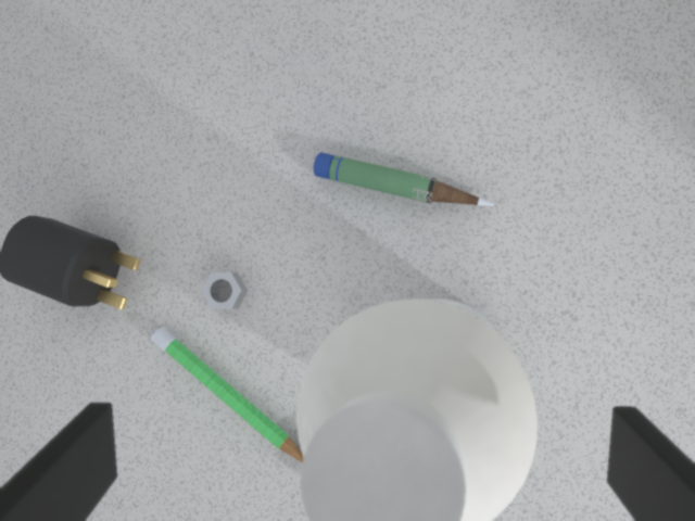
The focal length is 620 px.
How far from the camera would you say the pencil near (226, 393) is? roughly 32.1 cm
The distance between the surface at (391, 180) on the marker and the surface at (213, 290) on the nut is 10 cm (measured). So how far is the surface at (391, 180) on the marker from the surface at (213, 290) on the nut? 10 cm
